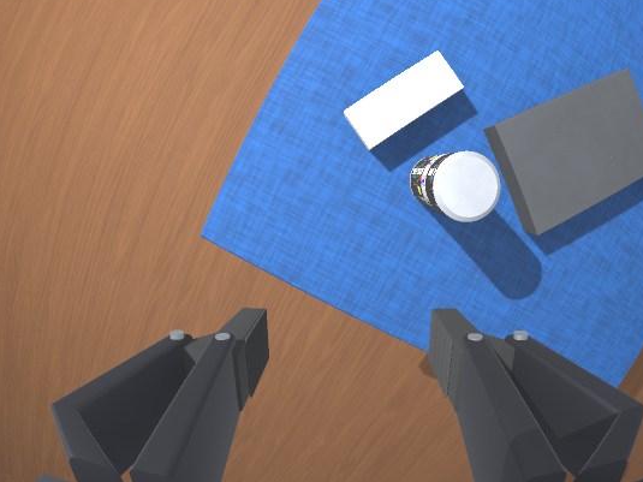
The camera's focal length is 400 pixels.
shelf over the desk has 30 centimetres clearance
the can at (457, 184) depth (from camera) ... 27 centimetres
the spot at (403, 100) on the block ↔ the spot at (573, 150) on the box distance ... 19 centimetres
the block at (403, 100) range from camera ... 36 centimetres
